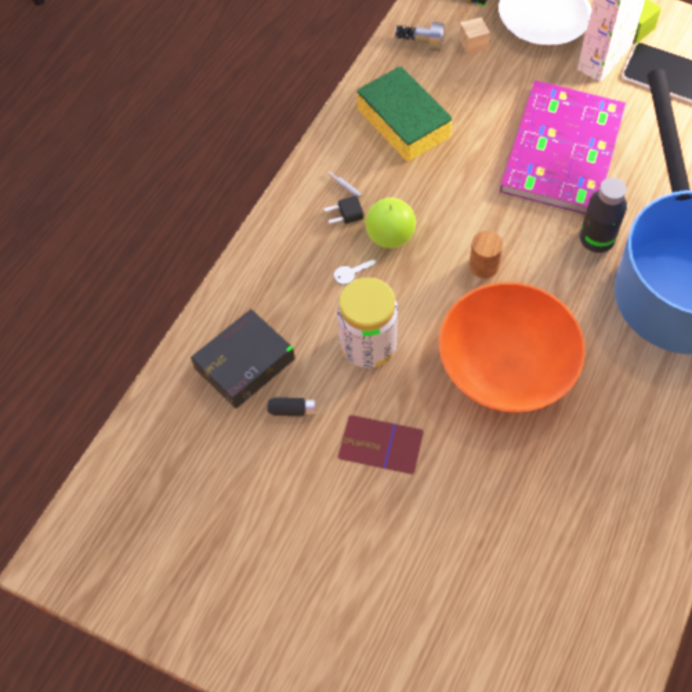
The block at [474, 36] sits 137.8 centimetres from the camera.
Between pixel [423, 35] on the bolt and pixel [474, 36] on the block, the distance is 7 centimetres.
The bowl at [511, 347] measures 15.8 centimetres across.
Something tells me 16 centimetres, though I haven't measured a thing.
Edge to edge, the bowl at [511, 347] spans 15.8 centimetres.
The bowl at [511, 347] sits 117.2 centimetres from the camera.
